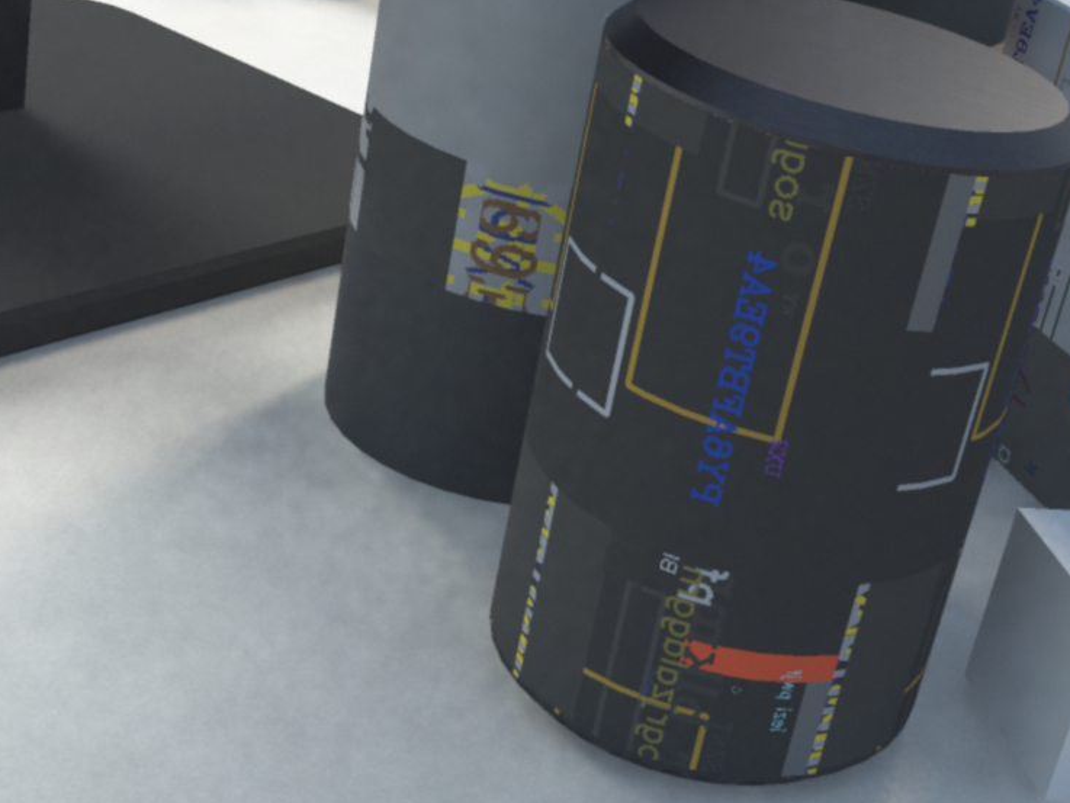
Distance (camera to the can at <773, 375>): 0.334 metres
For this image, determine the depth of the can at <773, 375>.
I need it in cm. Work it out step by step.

Depth = 33.4 cm (given)
No estimate is needed, so the answer is 33.4 cm.
